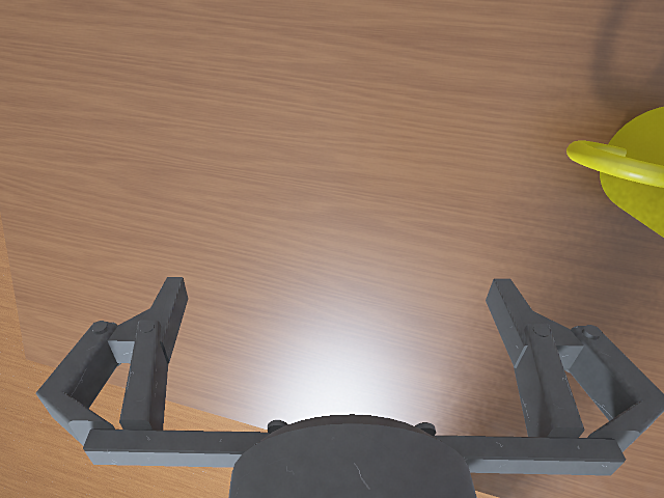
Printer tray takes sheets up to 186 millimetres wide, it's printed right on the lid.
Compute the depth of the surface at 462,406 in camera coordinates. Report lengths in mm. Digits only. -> 394
